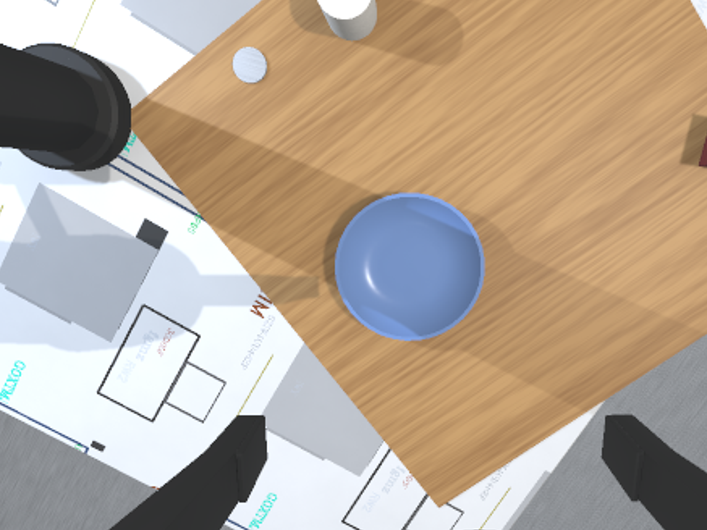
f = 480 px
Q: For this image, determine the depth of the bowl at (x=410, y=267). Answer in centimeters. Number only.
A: 38.9
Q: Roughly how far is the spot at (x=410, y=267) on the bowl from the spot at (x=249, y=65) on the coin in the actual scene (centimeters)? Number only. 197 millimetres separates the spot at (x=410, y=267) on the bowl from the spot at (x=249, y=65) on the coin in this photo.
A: 19.7
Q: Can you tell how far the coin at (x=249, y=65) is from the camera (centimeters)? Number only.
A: 38.1
